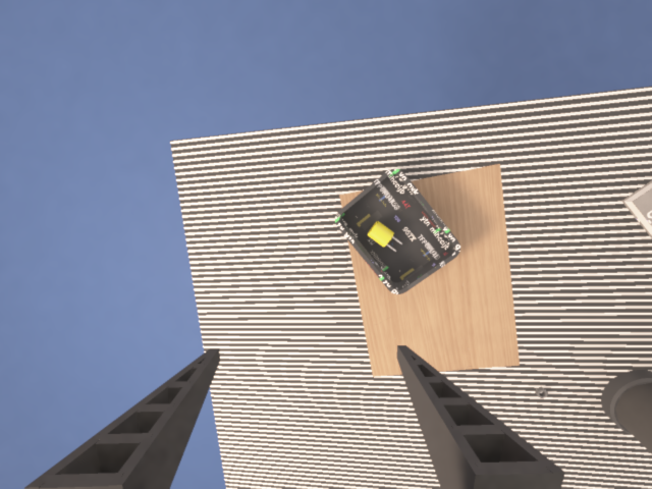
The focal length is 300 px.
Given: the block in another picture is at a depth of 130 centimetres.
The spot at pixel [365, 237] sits 44 centimetres from the camera.
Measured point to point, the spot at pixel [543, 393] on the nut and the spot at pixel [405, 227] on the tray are 31 centimetres apart.
